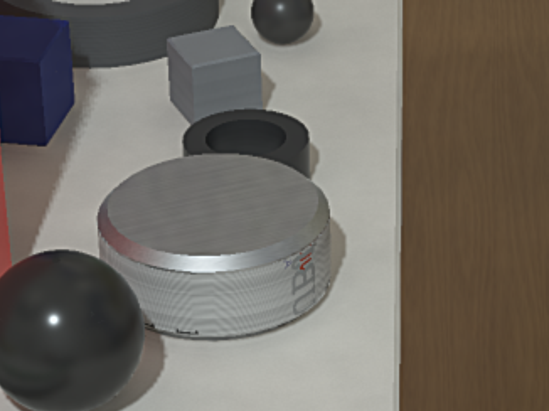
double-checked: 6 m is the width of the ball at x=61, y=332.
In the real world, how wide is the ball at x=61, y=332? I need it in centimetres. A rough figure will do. About 6 cm, going by the photo. Is 6 m a typo?
